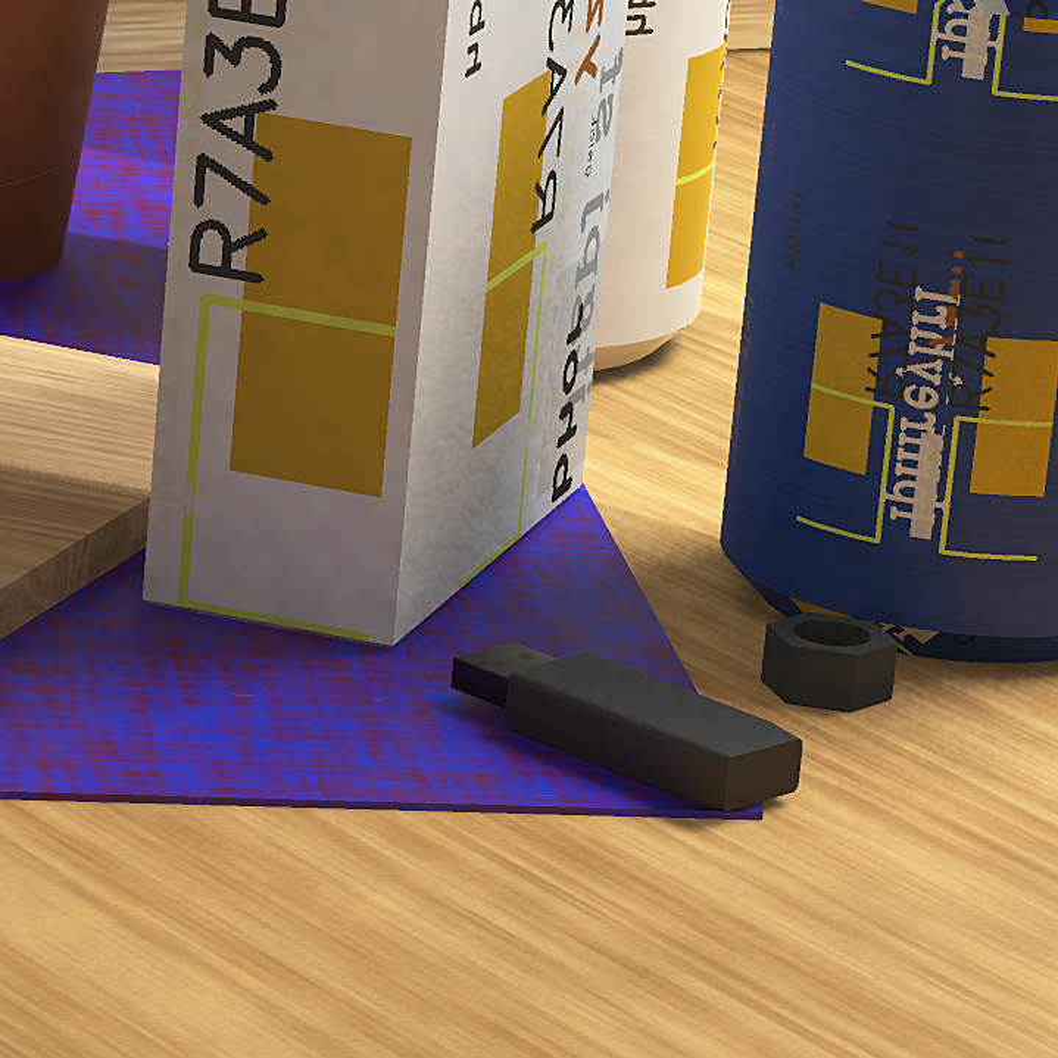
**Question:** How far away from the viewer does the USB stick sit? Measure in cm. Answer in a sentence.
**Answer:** The z-distance from the camera to the USB stick is 84.2 cm.

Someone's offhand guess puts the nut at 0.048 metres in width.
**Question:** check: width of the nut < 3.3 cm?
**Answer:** yes

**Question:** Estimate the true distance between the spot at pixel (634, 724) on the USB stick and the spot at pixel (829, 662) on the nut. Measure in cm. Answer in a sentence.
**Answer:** The vector from the spot at pixel (634, 724) on the USB stick to the spot at pixel (829, 662) on the nut has a length of 4.8 cm.

